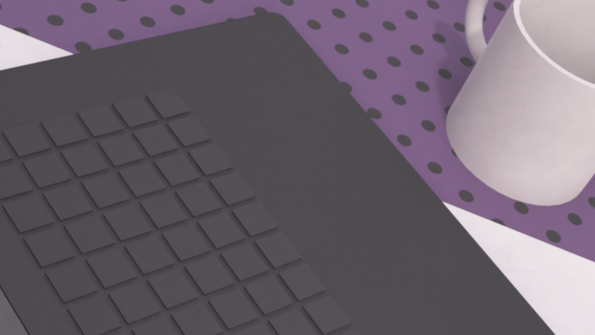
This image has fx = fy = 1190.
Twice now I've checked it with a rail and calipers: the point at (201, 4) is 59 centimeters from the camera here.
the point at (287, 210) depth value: 50 centimeters
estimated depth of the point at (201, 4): 59 centimeters
